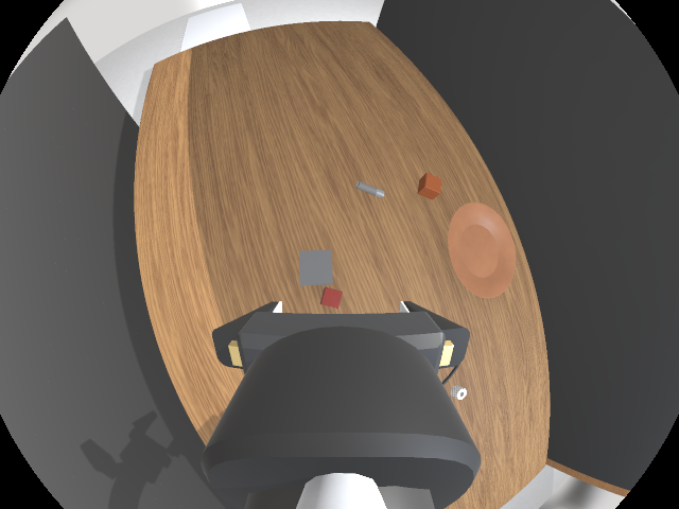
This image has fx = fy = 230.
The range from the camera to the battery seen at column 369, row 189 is 39 centimetres.
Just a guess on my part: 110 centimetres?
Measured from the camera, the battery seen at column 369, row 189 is 39 centimetres away.
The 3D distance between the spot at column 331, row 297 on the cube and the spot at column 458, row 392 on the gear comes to 29.6 centimetres.
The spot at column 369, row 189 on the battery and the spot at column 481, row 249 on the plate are 25.8 centimetres apart.
